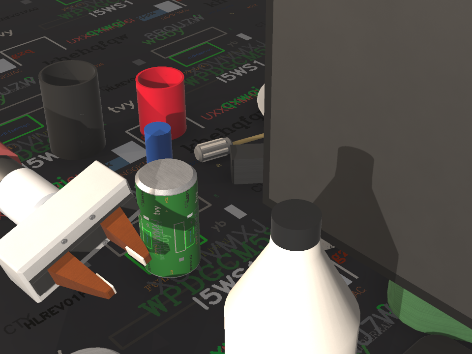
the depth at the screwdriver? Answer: 1058 mm.
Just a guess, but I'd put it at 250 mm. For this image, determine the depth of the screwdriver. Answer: 1058 mm.
